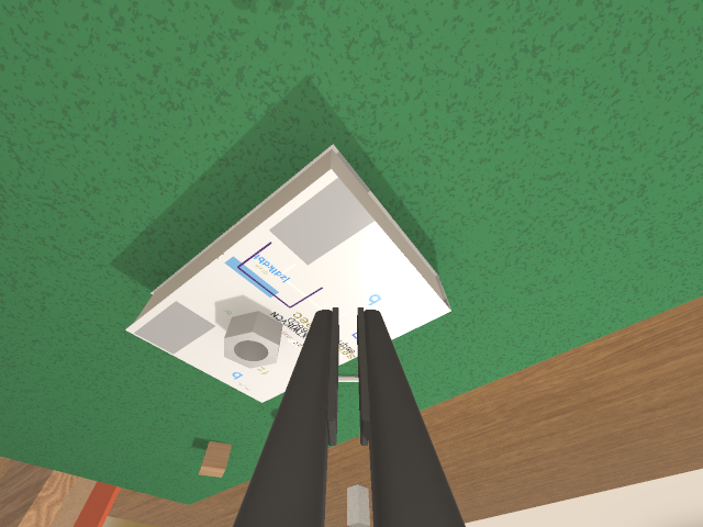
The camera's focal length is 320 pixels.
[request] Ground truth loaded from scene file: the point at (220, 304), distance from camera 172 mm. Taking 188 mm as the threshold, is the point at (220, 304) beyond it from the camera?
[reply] no
